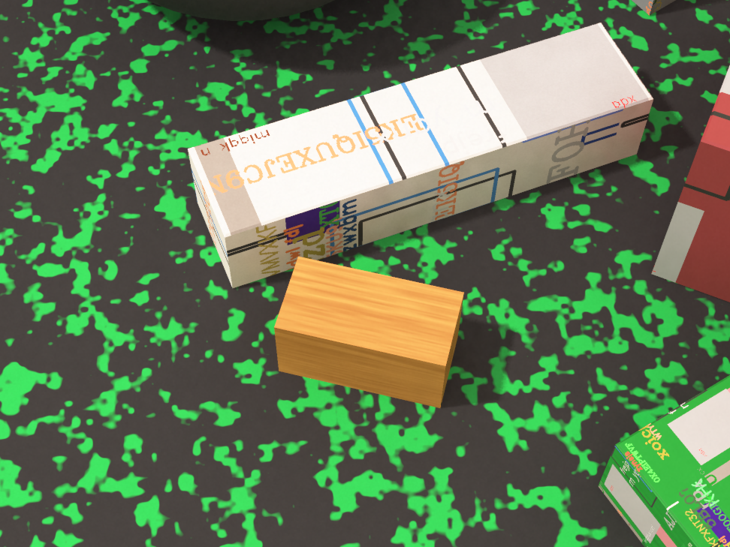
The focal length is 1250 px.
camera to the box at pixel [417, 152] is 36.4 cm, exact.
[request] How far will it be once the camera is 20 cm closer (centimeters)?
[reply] That would be 16.4 cm.
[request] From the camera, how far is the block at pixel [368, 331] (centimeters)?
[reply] Depth: 33.6 cm.
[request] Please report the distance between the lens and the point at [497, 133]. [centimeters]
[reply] The camera is 36.8 cm from the point at [497, 133].
